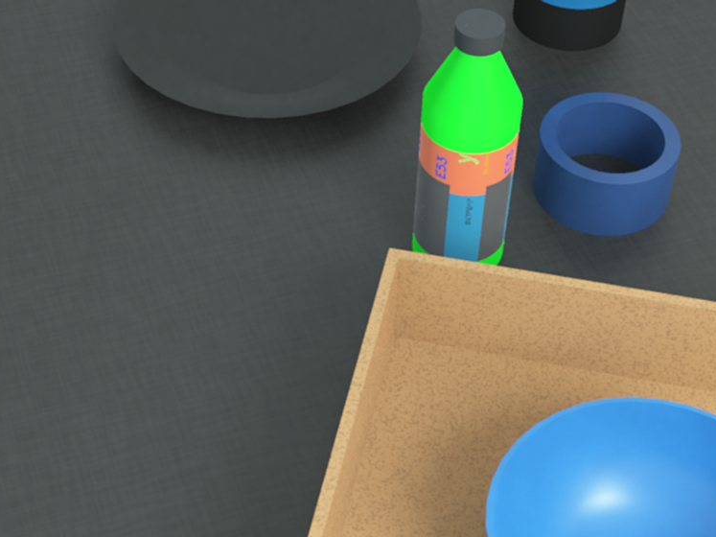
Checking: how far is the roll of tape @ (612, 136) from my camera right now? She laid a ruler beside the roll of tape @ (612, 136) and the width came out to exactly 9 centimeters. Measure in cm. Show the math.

Physical span ~ 9.0 cm (your figure)
Edges: (537, 152), (674, 175)
Span in pixels = sqrt((674 - 537)**2 + (175 - 152)**2) = 139 px
Focal length ~ 1480 px
Distance = focal length * physical span / span in pixels = 1480 * 9.0 / 139 = 95.8 cm
